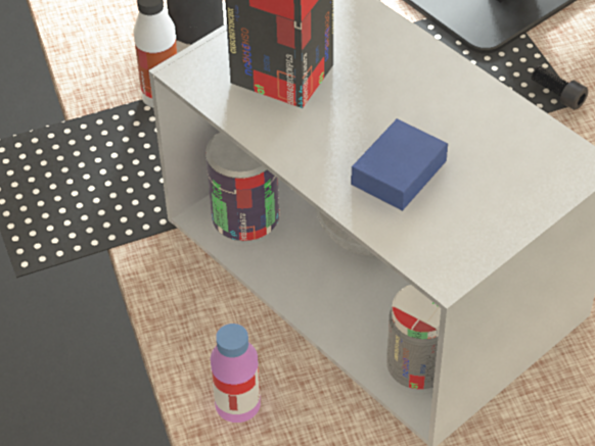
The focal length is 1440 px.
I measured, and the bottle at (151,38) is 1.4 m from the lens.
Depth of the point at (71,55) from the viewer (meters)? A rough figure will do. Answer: 1.5 m
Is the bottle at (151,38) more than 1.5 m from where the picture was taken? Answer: No
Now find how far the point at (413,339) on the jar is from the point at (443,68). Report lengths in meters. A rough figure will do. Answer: 0.2 m
